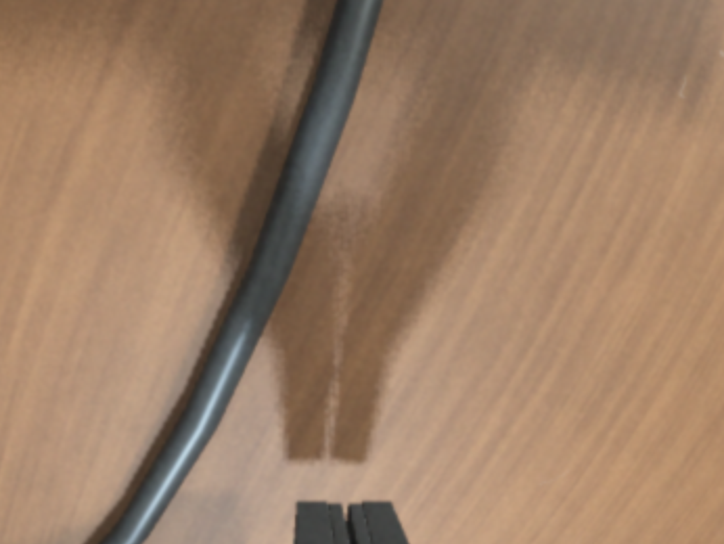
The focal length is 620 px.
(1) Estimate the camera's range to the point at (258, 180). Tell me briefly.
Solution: I'd say 90 mm.
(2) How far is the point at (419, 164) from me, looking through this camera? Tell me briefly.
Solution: Maybe 93 mm.
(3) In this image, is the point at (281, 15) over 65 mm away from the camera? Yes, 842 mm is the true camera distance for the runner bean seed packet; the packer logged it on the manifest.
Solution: yes
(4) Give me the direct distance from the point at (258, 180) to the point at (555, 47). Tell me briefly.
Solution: Roughly 51 mm.
